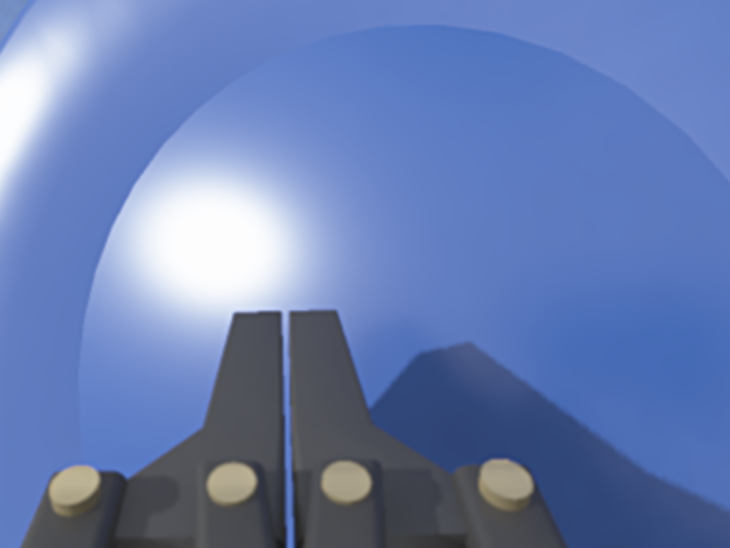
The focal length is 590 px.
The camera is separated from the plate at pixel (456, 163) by 11 cm.
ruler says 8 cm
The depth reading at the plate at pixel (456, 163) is 8 cm.
